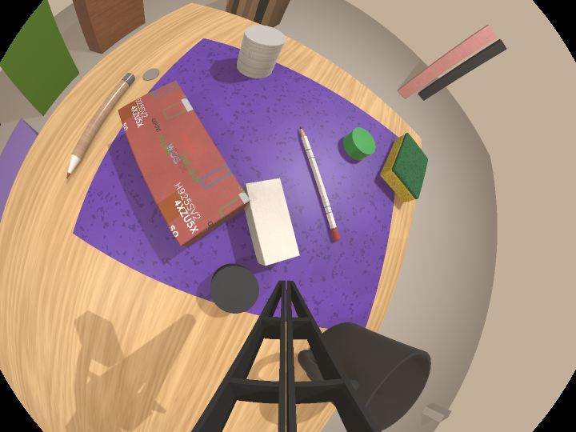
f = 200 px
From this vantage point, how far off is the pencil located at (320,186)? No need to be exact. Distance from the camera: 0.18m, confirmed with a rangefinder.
0.18m.

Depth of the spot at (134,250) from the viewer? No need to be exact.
0.12m.

